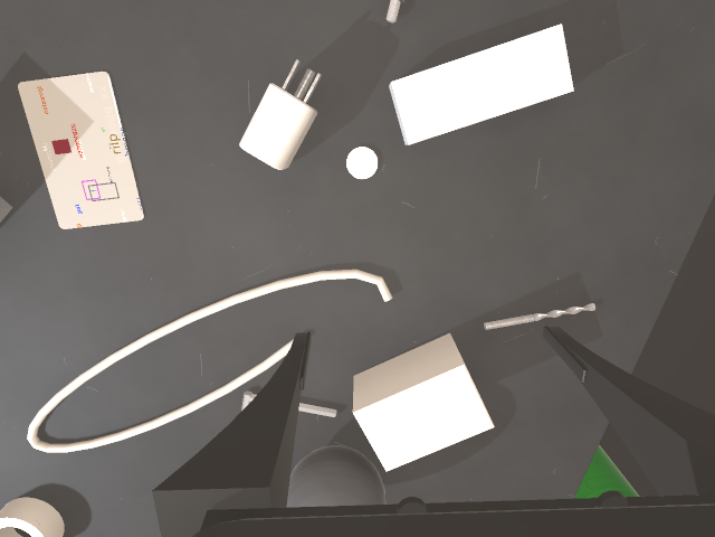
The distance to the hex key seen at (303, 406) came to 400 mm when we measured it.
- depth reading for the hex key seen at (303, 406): 400 mm
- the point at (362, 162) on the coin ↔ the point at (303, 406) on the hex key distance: 214 mm
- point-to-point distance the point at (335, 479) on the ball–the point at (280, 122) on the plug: 266 mm
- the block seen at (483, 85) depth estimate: 311 mm
